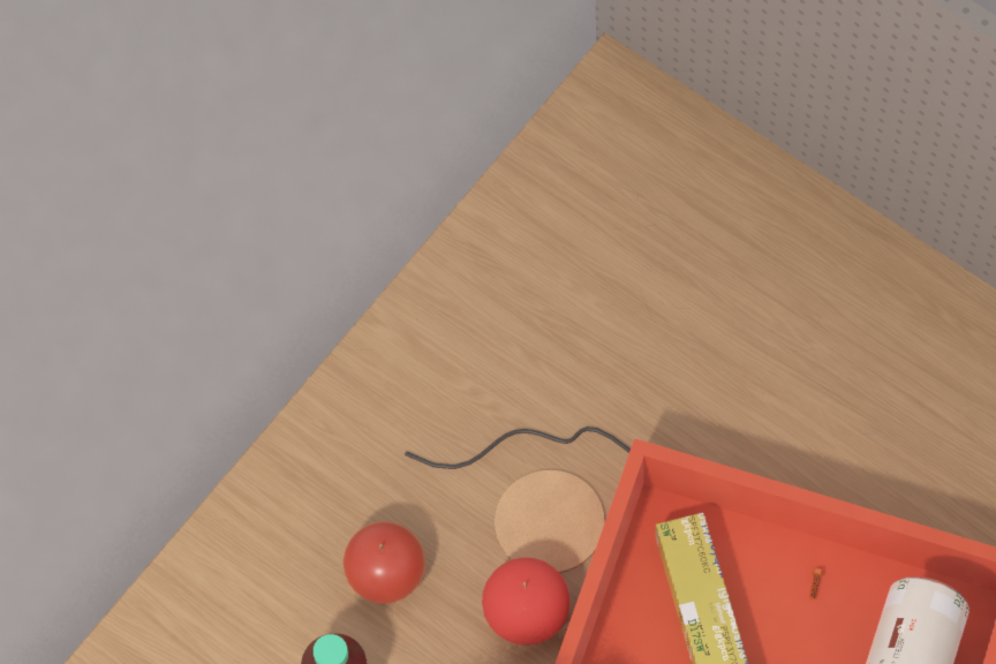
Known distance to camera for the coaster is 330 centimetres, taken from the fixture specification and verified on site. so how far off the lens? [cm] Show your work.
Distance = 330.0 cm (your figure)
So the depth is 330.0 cm.
